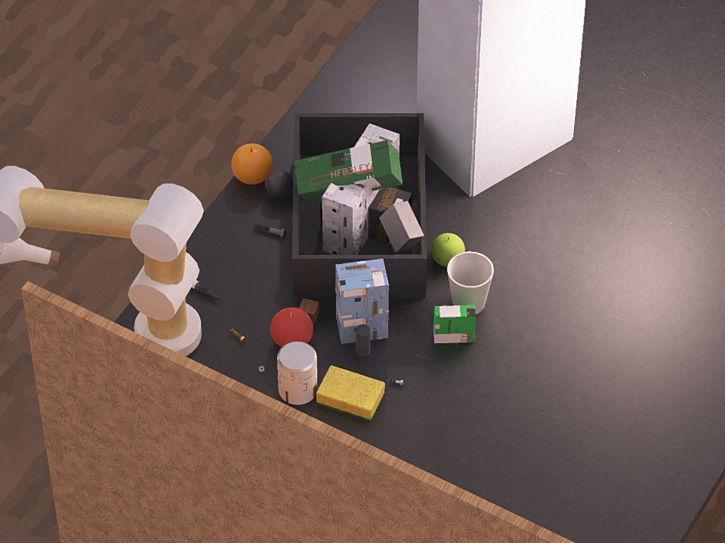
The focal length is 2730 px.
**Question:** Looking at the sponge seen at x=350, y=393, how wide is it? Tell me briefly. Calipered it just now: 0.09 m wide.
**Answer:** 0.09 m wide.

